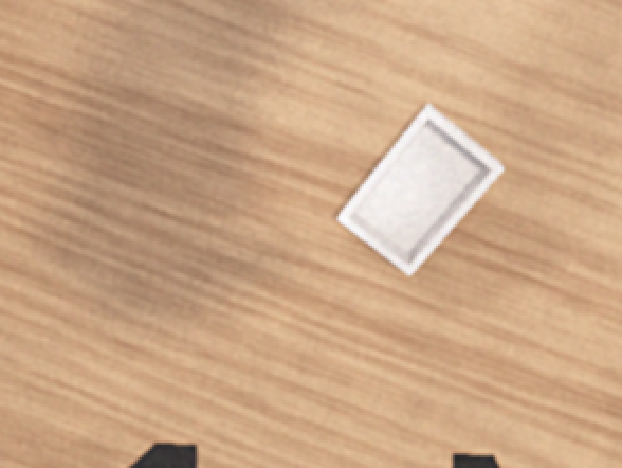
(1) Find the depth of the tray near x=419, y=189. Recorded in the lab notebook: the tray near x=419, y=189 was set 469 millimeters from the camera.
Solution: 469 millimeters
